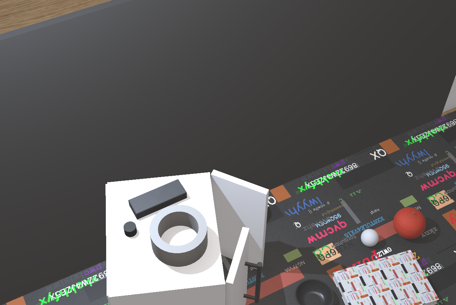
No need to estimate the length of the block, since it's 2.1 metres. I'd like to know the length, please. About 0.11 metres, going by the photo. Is 2.1 metres a typo?
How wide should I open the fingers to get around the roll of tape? I'd estimate 0.1 metres.
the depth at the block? Around 1.3 metres.
